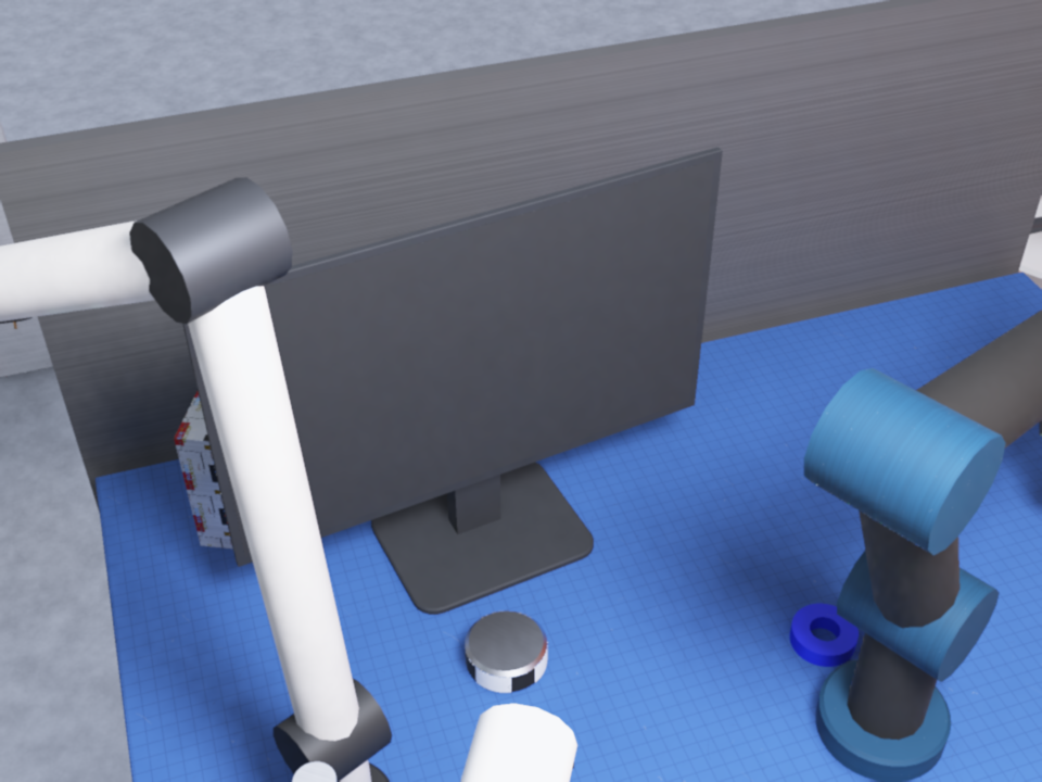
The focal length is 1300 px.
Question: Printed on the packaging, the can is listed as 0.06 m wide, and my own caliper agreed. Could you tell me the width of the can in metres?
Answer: 0.06 m

